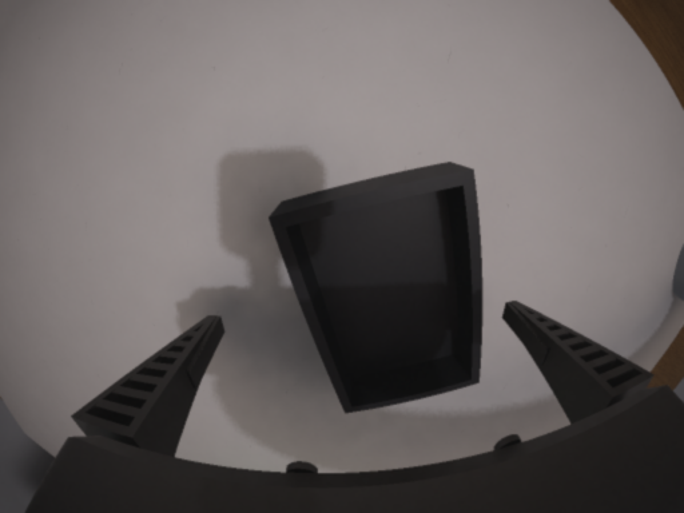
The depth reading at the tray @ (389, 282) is 5.9 inches.
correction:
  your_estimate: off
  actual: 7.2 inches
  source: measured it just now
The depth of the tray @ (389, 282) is 7.2 inches.
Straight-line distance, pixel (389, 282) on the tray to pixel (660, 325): 15.9 inches.
